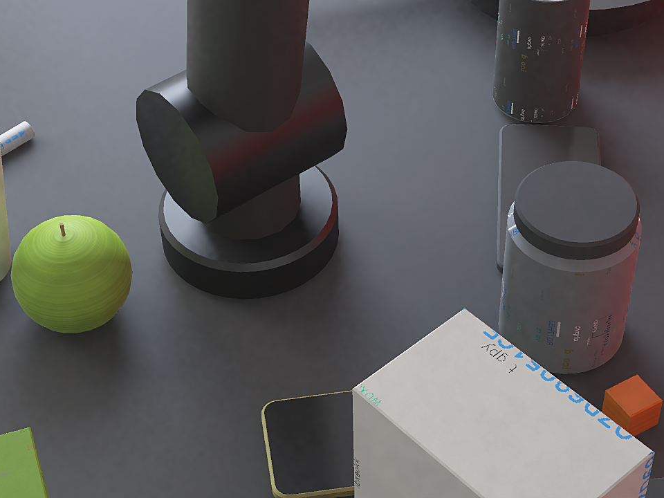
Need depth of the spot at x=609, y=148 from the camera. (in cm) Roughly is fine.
113
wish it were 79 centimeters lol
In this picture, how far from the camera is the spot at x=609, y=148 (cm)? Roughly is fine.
113
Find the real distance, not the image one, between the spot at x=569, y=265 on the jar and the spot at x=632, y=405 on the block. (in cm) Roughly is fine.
10
